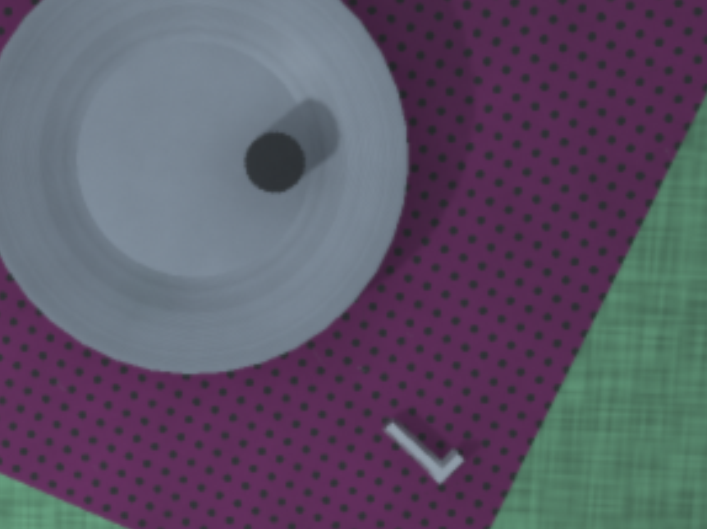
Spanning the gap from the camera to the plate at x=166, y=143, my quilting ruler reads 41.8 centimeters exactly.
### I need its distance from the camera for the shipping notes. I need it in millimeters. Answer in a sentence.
The camera is separated from the plate at x=166, y=143 by 418 mm.

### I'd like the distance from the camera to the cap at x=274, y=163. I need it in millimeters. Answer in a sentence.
The z-distance from the camera to the cap at x=274, y=163 is 407 mm.

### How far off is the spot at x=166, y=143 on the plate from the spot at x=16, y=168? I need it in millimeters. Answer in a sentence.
Measured point to point, the spot at x=166, y=143 on the plate and the spot at x=16, y=168 are 67 mm apart.

